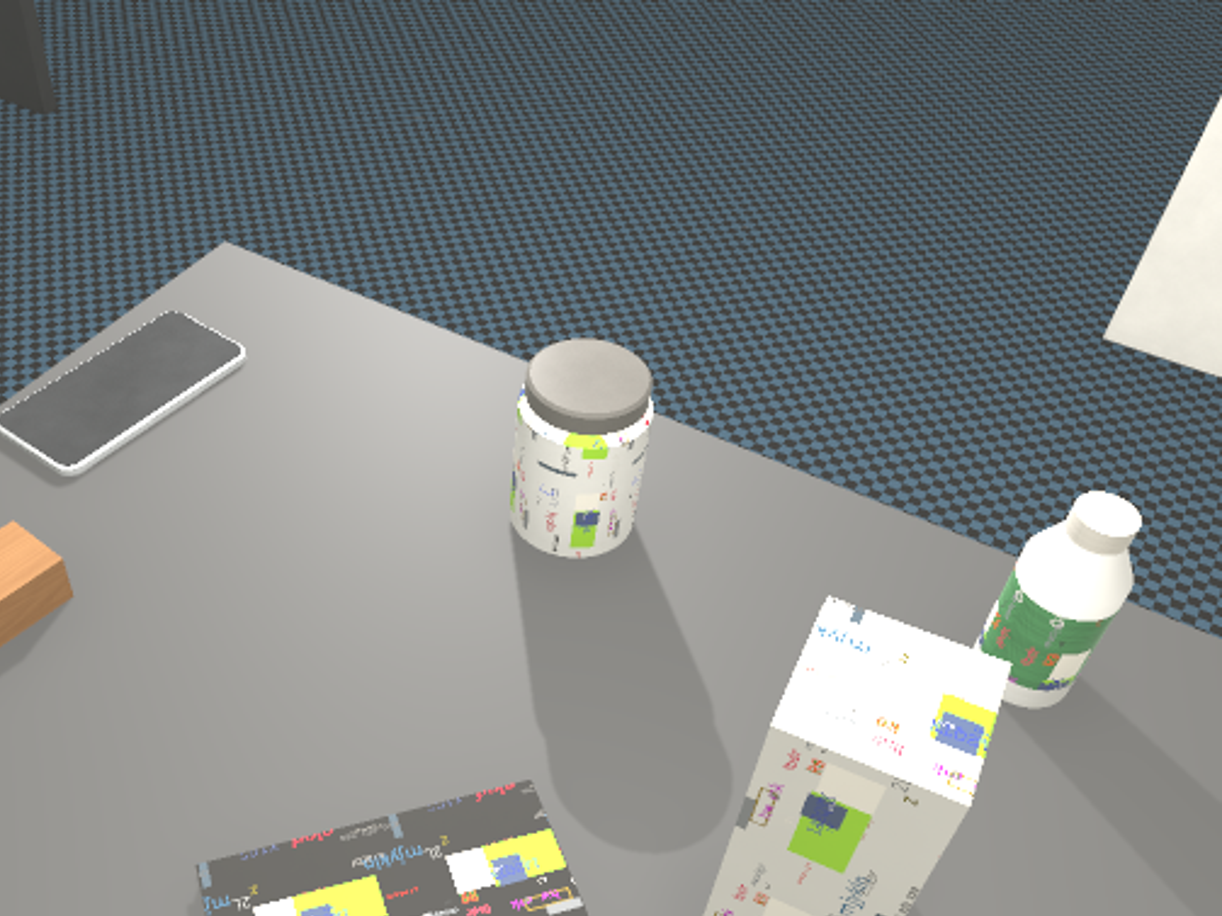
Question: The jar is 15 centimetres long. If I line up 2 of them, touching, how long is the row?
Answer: That would be 30 centimetres.

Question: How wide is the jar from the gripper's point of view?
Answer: The jar has a width of 9 centimetres.

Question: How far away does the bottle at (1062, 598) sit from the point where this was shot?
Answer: Relative to the camera, the bottle at (1062, 598) sits at a depth of 77 centimetres.

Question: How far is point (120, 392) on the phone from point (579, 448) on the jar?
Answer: Measured in 3D, the distance from point (120, 392) on the phone to point (579, 448) on the jar is 40 centimetres.

